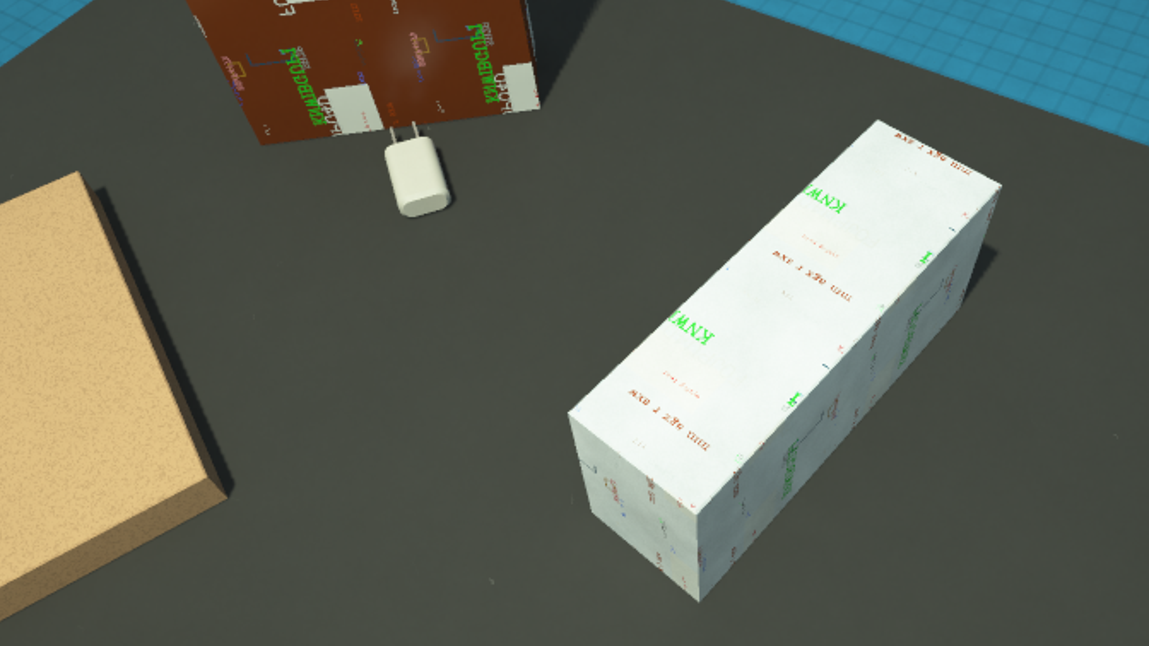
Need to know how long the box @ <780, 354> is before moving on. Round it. 8 in
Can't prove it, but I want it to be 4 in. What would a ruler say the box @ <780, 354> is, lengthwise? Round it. 8 in
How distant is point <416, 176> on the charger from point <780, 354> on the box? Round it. 10 in
